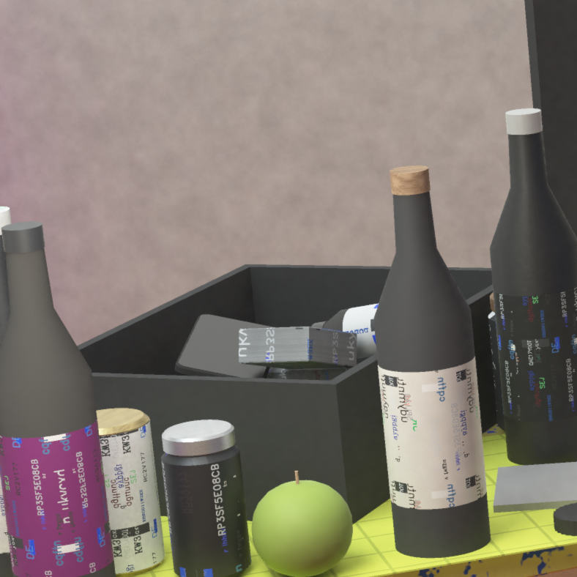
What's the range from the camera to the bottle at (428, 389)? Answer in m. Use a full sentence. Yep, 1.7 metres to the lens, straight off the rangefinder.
Relative to the camera, the bottle at (428, 389) sits at a depth of 1.7 metres.
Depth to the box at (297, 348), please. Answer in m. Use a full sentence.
Along the camera's viewing axis, the box at (297, 348) is 1.89 metres out.
